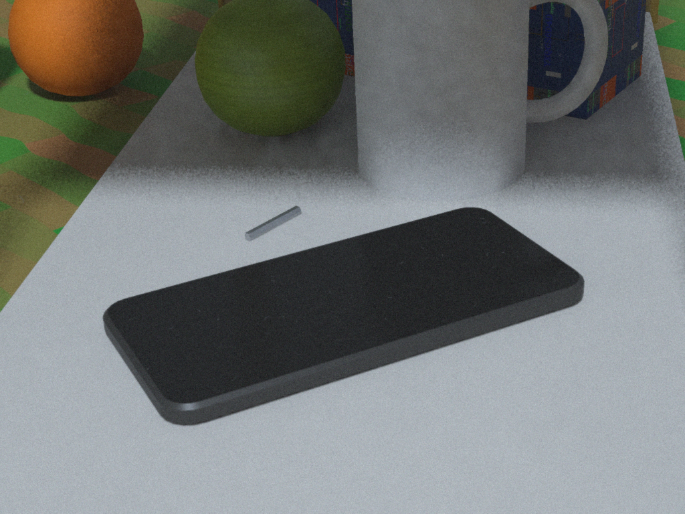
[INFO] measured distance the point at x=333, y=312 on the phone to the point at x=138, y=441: 8.5 centimeters.
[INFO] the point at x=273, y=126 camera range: 57.6 centimeters.
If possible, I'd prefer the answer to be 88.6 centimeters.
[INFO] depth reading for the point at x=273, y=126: 57.6 centimeters.
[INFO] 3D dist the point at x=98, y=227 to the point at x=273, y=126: 10.1 centimeters.
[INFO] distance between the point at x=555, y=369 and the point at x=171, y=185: 21.4 centimeters.
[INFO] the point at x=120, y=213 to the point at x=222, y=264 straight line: 6.8 centimeters.
